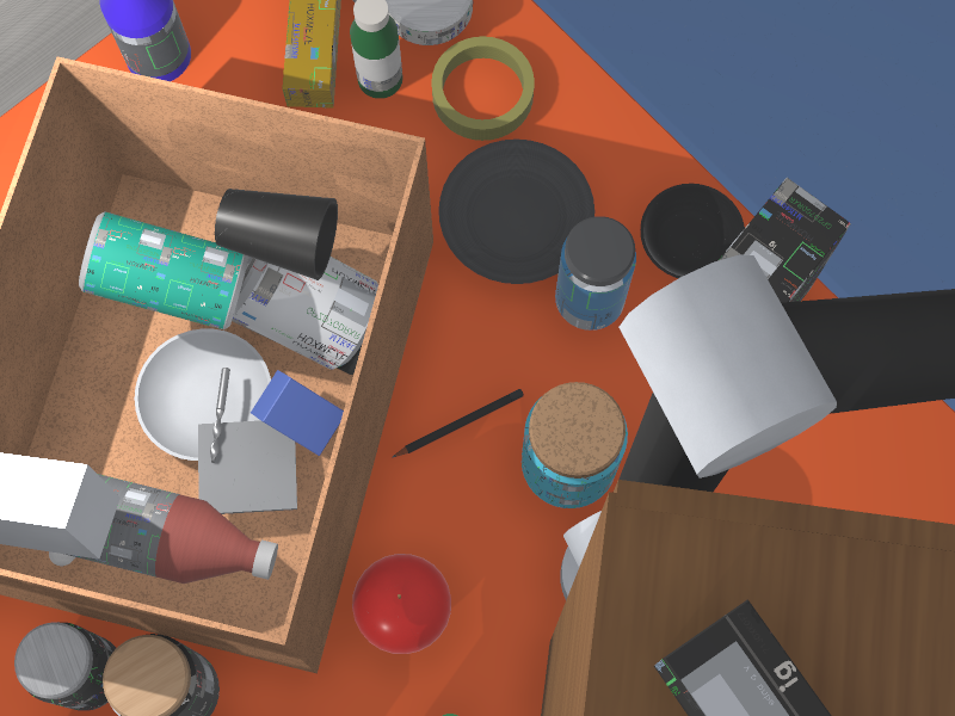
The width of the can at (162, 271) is 2.5 inches.
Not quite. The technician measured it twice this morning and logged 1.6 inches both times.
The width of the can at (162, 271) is 1.6 inches.
